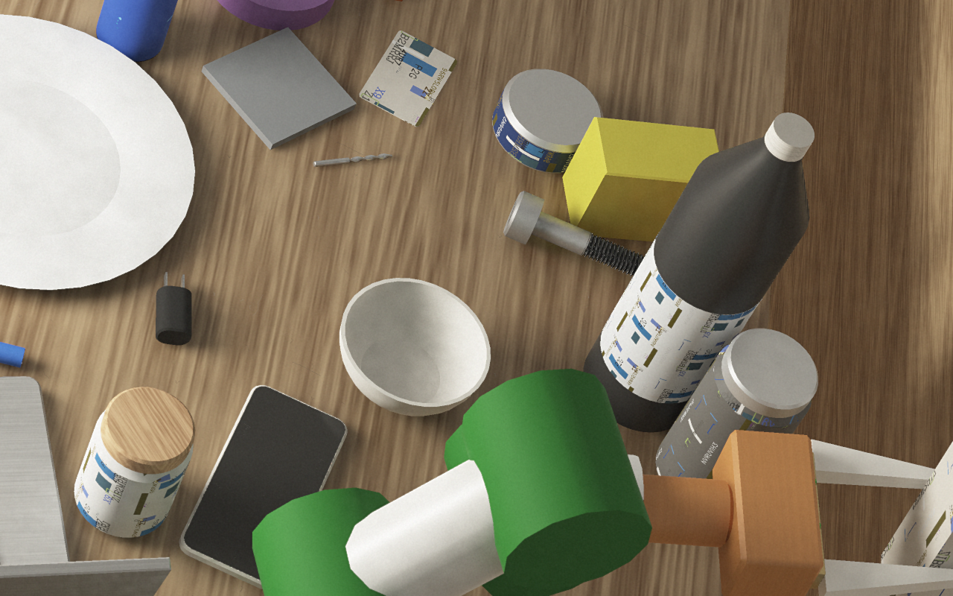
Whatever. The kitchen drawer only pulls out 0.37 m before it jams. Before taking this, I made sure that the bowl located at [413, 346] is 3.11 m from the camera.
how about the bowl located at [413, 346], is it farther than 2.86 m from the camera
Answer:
Yes.
